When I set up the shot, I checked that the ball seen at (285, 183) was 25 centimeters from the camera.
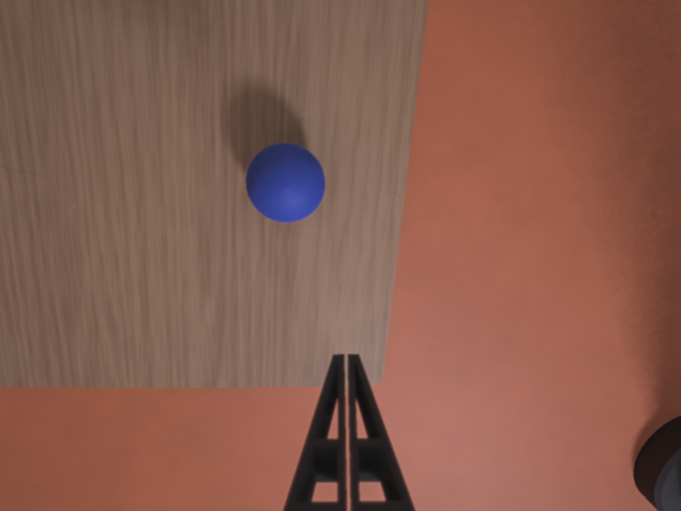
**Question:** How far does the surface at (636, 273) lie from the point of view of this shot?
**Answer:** 36 centimeters

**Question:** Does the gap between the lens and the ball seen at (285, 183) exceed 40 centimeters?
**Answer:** no

